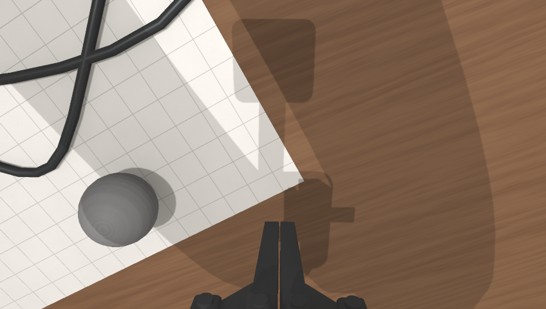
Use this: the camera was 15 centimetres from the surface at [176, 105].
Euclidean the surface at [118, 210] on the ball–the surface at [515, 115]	17.9 centimetres.
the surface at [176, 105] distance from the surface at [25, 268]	12.8 centimetres.
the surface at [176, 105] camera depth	15 centimetres.
